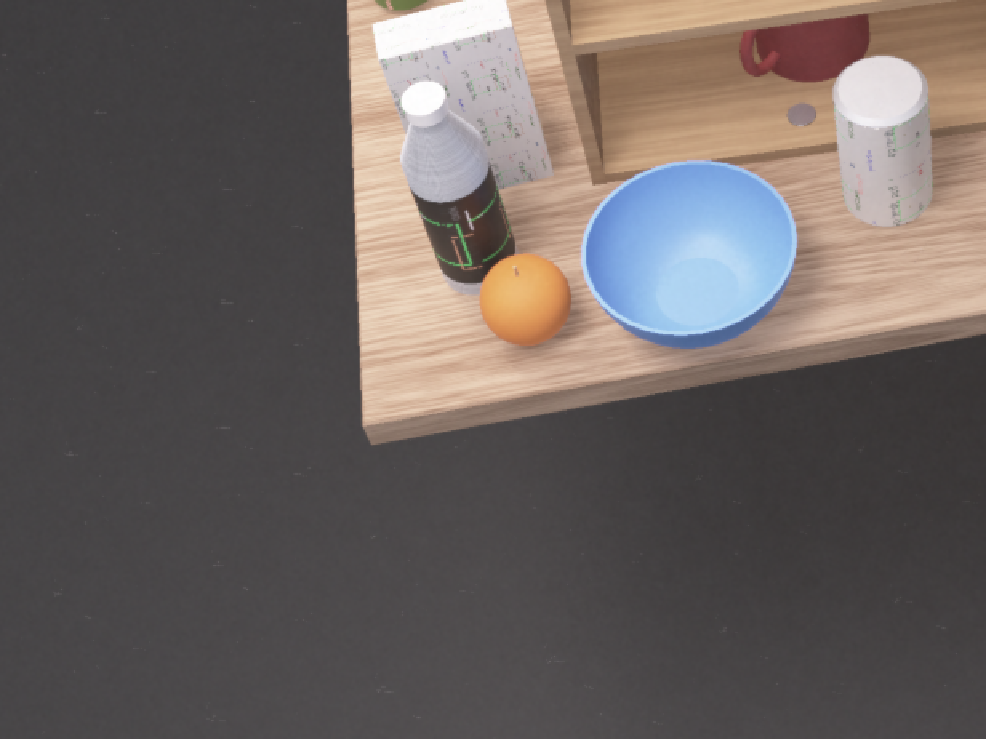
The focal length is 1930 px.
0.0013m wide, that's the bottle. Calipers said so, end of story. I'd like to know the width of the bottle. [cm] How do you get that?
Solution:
0.0013m can't be right, so I'll go by the picture.
Distance ≈ 135.5 cm
Endpoints: (415, 201), (492, 172)
Size in the image = √((492 − 415)² + (201 − 172)²) = 82 px
True size = distance × size in the image / focal length = 135.5 × 82 / 1930 = 5.8 cm
